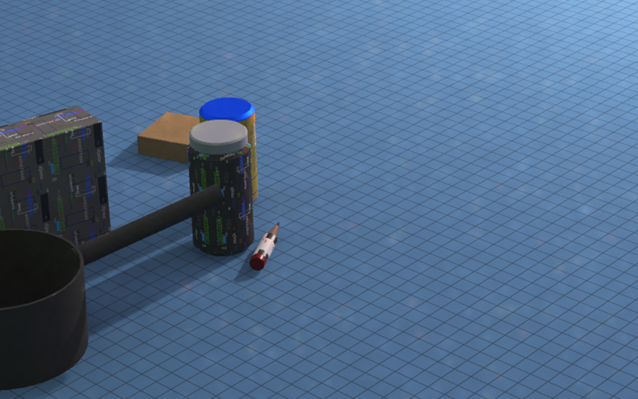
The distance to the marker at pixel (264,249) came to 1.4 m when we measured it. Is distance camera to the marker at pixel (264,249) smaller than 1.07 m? No.
